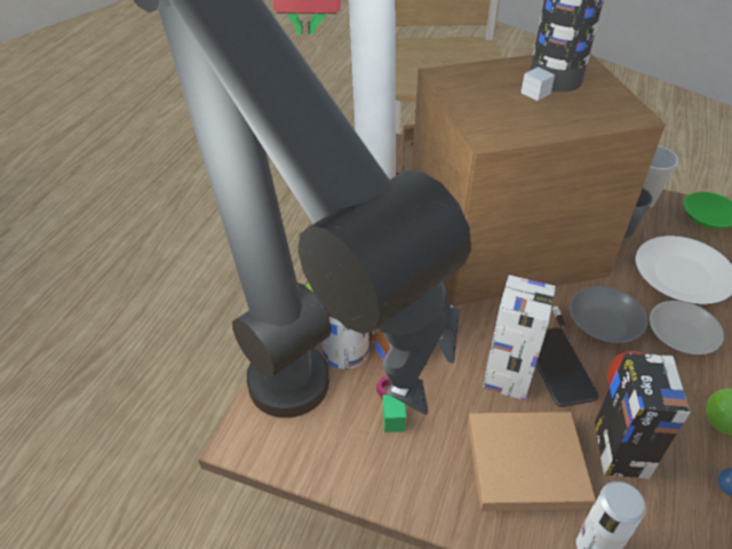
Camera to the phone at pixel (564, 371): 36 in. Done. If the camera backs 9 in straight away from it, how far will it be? 45 in.
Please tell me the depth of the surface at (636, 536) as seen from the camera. 29.9 in.
